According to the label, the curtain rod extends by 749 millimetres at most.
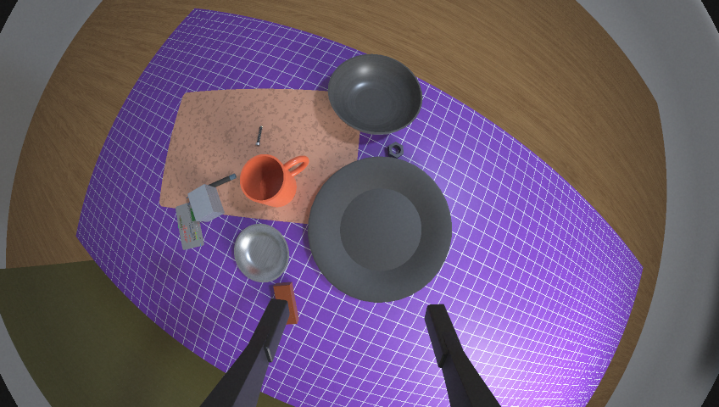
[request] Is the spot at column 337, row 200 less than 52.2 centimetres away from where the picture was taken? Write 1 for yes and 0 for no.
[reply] 1
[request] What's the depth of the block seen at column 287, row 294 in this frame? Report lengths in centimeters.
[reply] 37.7 centimetres.
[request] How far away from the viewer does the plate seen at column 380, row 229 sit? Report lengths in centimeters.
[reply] 41.7 centimetres.
